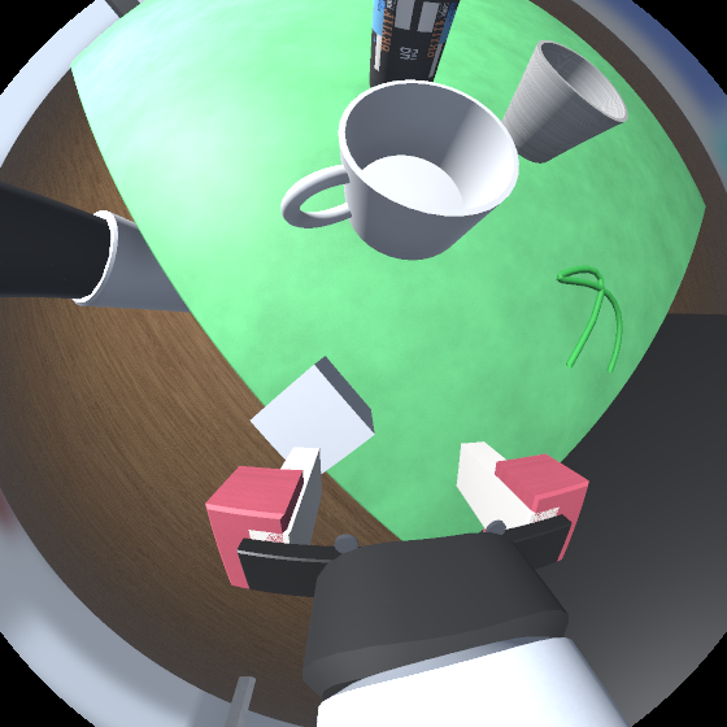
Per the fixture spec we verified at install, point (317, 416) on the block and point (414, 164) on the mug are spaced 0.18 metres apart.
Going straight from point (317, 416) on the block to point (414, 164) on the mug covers 0.18 metres.
